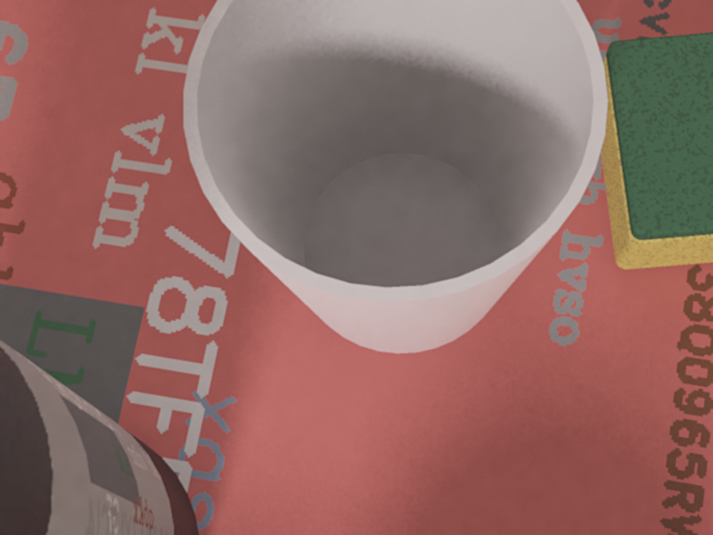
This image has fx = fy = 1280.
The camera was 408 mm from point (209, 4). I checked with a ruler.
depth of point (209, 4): 408 mm
